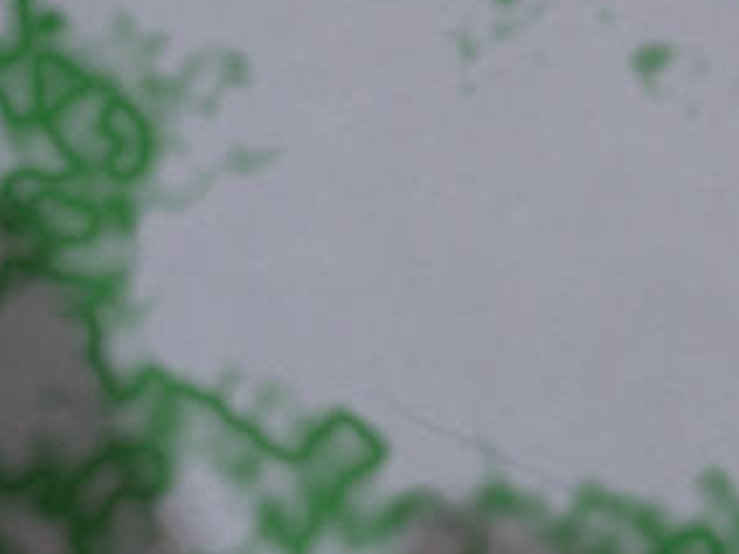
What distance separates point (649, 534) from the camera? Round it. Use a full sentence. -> Point (649, 534) sits 15 centimeters from the camera.
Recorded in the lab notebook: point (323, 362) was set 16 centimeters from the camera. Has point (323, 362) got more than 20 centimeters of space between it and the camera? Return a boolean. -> False
